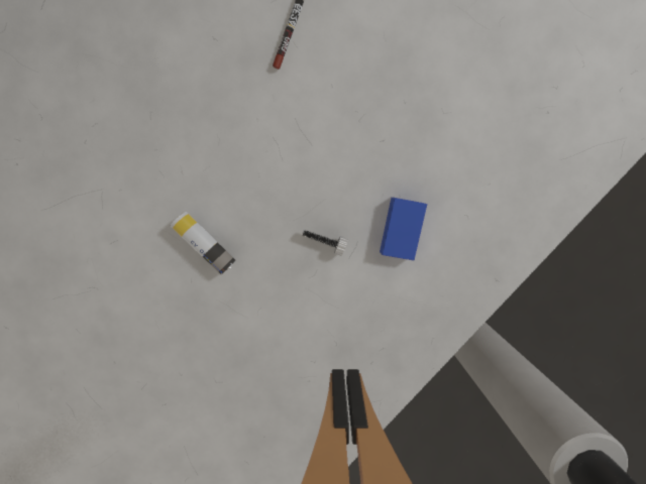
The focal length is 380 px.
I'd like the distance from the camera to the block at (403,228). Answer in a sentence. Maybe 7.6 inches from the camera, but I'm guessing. Measured from the camera, the block at (403,228) is 14.8 inches away.
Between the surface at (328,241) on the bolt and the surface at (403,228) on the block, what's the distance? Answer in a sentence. Going straight from the surface at (328,241) on the bolt to the surface at (403,228) on the block covers 3 inches.
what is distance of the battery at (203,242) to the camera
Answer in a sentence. The distance from the camera to the battery at (203,242) is 14.6 inches.
